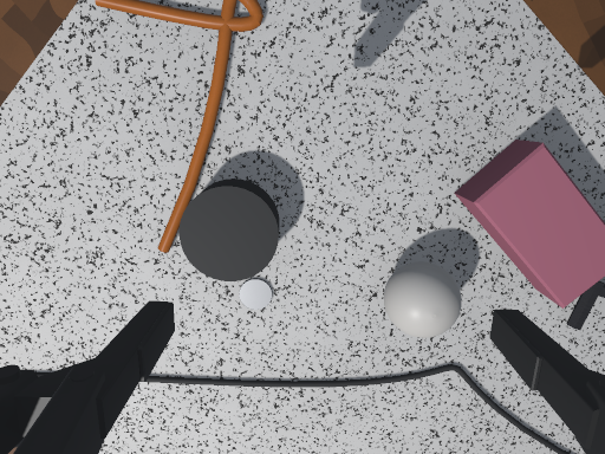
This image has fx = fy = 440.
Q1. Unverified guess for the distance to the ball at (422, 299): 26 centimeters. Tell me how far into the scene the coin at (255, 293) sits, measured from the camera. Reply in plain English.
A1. The coin at (255, 293) is at a depth of 26.5 centimeters.

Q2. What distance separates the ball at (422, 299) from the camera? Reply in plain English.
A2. The distance between the lens and the ball at (422, 299) is 22.8 centimeters.

